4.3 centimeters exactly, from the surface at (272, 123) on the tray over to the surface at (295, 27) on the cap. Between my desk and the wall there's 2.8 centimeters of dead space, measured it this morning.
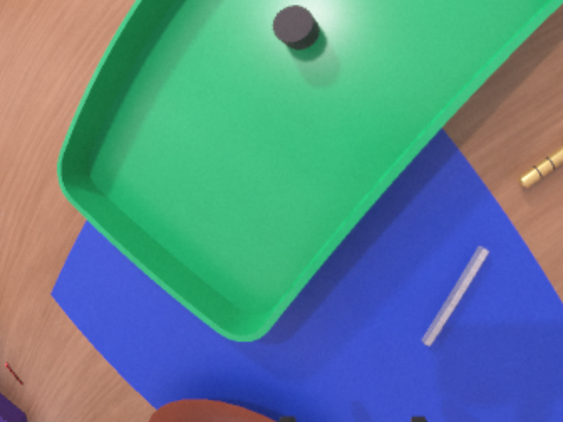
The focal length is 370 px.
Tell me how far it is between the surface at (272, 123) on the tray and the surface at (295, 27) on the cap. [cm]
4.3
